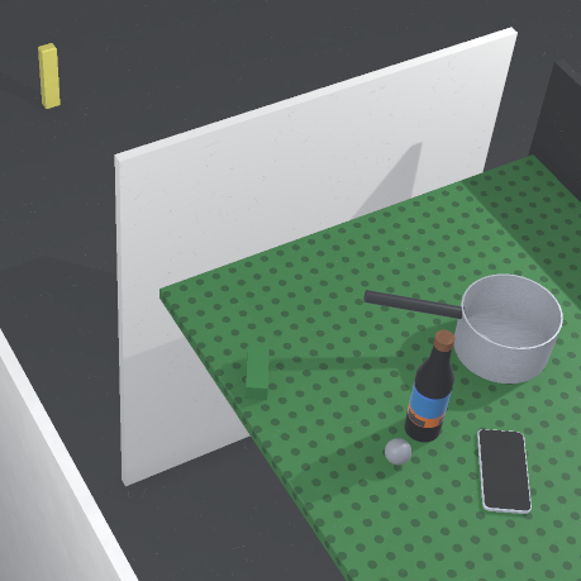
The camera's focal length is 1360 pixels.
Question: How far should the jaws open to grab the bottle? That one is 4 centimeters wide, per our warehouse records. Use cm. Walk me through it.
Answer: True size = 4.0 cm (given)
Answer: 4.0 cm
